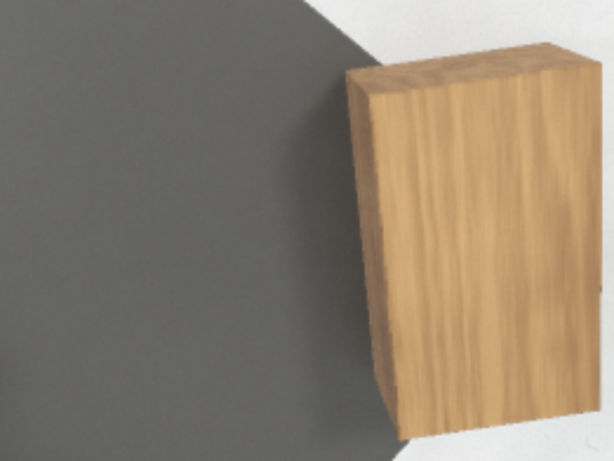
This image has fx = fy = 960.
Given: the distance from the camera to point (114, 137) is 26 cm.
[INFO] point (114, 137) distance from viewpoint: 26 cm
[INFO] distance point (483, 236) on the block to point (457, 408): 4.8 cm
